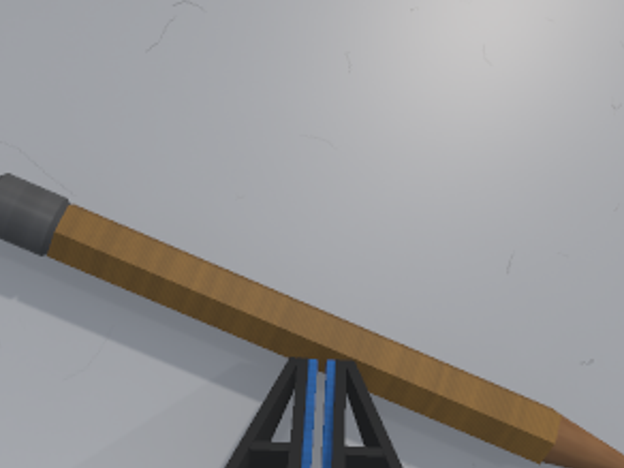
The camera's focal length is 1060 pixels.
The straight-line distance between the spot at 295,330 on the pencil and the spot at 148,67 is 57 mm.
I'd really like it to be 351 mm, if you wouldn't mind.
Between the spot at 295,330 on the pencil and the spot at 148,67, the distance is 57 mm.
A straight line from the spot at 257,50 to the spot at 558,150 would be 60 mm long.
